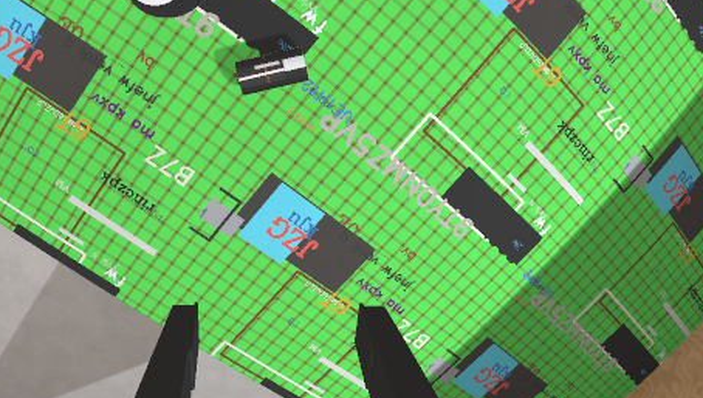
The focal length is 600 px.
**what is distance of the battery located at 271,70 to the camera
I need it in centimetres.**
42.3

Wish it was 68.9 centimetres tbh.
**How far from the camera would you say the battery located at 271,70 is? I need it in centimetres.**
42.3

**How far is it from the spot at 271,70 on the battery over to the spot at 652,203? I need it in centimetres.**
39.3

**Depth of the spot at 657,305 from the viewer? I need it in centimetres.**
60.8

